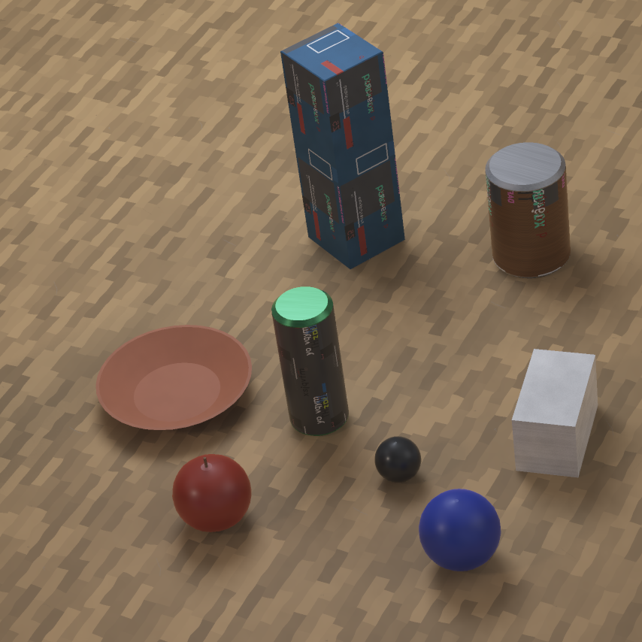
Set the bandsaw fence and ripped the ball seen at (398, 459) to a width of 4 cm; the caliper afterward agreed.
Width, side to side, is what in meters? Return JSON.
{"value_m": 0.04}
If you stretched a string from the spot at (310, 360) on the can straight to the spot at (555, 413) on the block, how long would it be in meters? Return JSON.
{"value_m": 0.22}
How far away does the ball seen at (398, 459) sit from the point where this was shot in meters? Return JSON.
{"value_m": 1.93}
